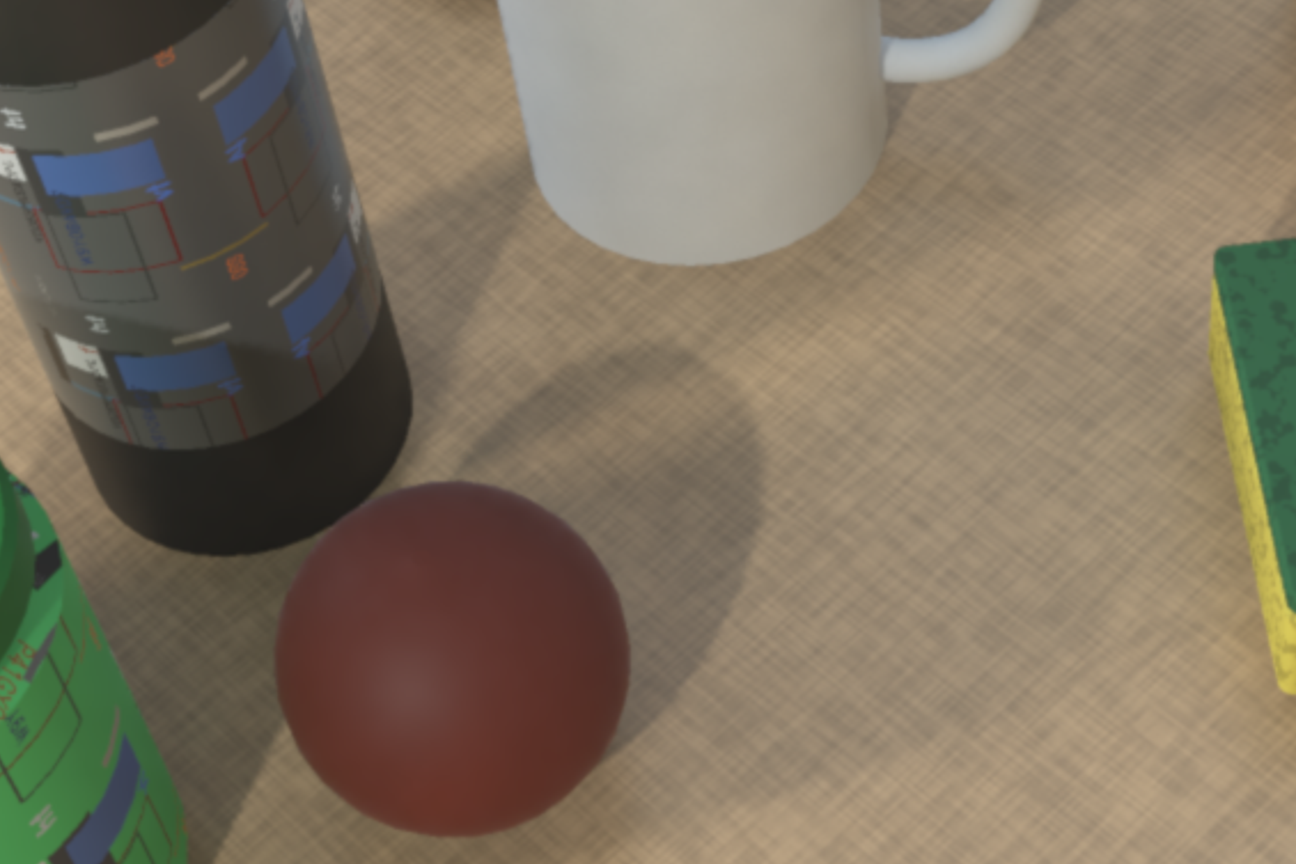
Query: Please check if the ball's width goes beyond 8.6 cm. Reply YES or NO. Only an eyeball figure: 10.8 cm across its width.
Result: NO
